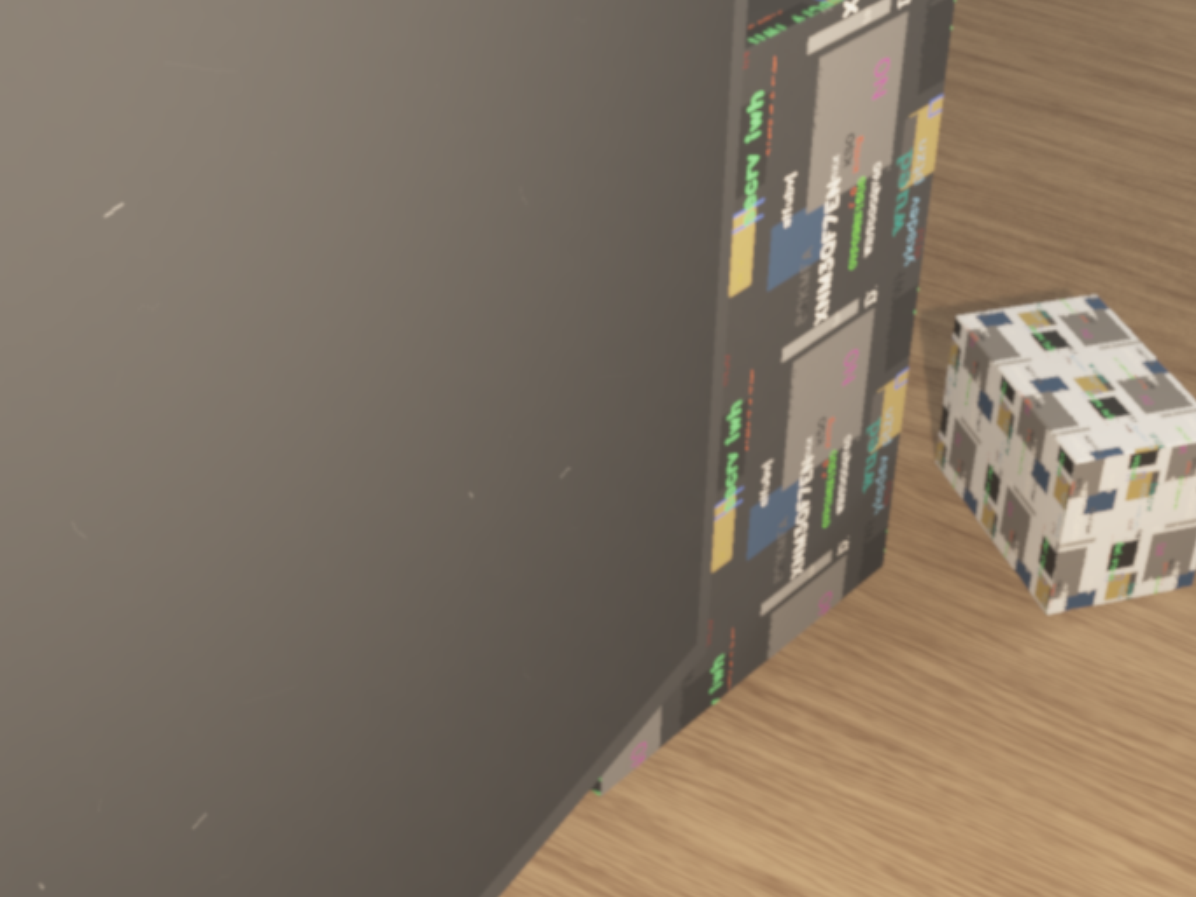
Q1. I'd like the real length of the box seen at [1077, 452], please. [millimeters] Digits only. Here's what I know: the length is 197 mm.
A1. 197

